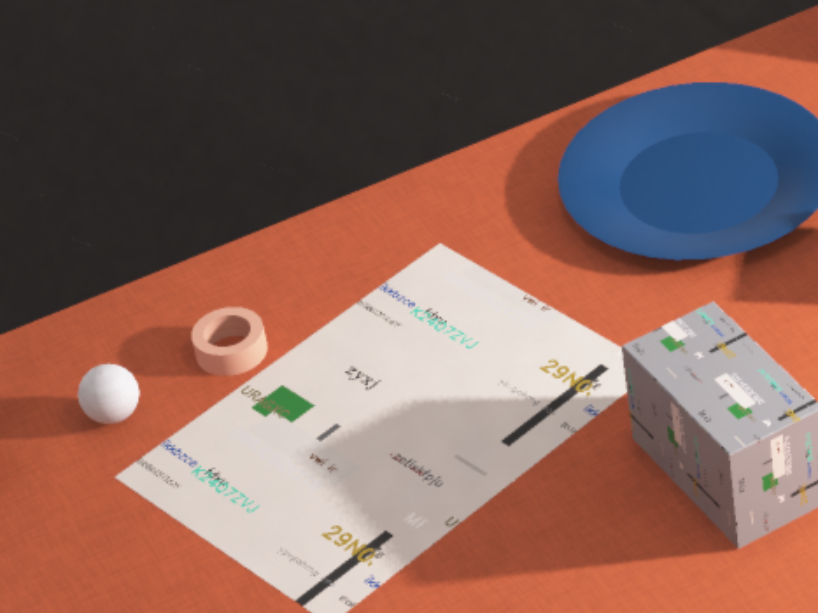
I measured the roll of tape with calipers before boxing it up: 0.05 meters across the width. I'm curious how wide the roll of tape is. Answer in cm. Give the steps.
Real size = 5.0 cm (your figure)
No estimate is needed, so the answer is 5.0 cm.
